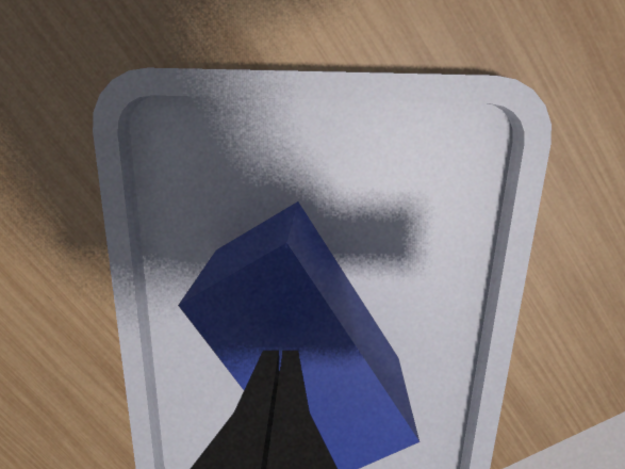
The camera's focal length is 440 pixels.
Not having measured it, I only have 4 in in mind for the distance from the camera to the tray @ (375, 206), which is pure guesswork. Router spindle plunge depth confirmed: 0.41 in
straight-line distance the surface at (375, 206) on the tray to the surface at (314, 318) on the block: 2 in
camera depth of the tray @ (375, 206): 6 in
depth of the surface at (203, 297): 4 in
